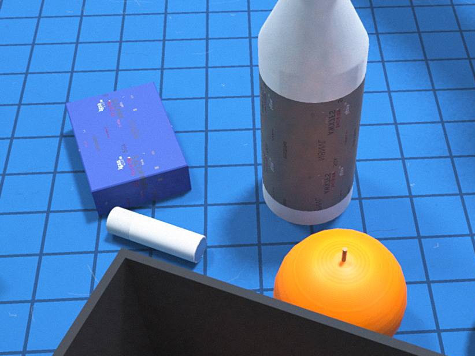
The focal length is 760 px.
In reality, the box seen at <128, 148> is 6.5cm wide.
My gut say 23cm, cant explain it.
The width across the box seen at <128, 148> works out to 6.5cm.
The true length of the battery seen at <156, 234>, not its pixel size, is 6.7cm.
